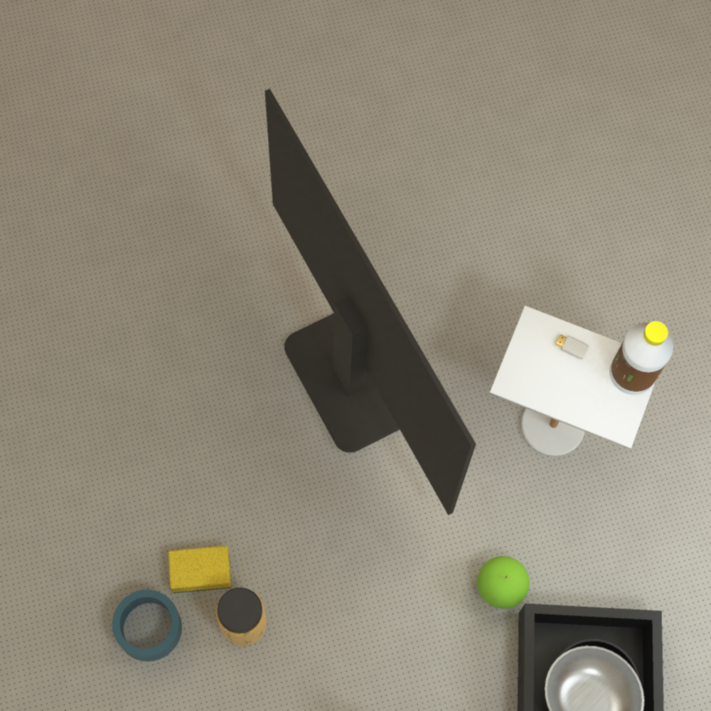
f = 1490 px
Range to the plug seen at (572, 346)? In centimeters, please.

212

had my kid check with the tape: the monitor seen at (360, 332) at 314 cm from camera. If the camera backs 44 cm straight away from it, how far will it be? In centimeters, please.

358

